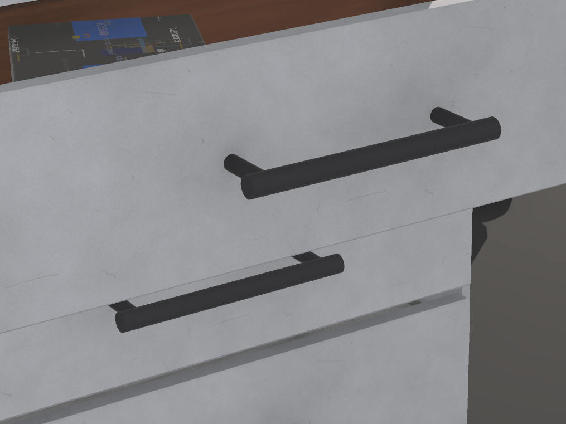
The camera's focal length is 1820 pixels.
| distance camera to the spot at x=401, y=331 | 1064 millimeters. |
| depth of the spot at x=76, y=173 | 761 millimeters. |
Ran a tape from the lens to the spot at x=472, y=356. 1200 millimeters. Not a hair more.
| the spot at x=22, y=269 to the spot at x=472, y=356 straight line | 533 millimeters. |
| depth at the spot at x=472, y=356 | 1200 millimeters. |
